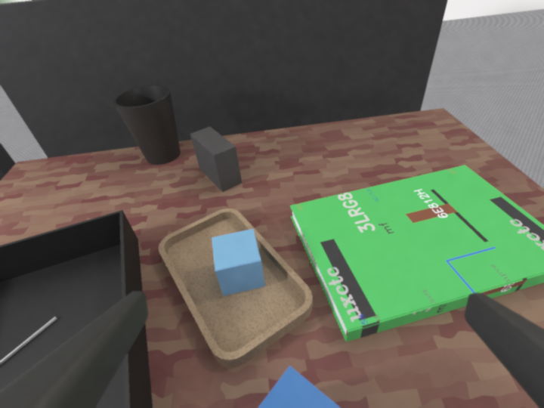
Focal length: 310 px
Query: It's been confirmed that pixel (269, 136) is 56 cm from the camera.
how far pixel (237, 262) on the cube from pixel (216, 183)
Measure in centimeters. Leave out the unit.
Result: 18.8
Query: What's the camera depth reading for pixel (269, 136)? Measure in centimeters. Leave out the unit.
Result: 56
